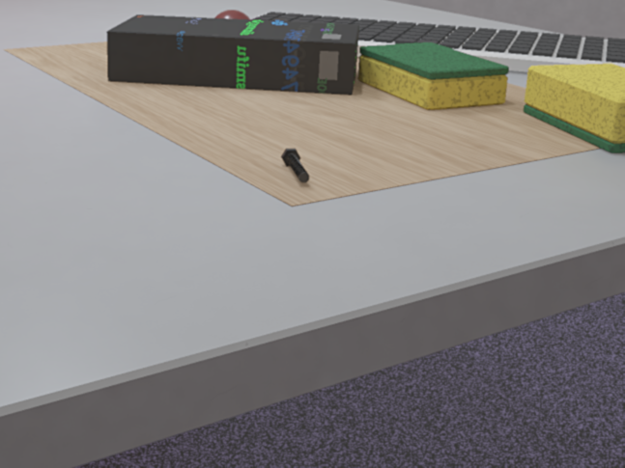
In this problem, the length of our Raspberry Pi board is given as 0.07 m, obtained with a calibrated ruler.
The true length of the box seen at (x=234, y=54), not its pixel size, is 0.18 m.
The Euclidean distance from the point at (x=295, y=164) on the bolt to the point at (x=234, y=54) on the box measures 0.21 m.
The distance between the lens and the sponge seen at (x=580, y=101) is 0.58 m.
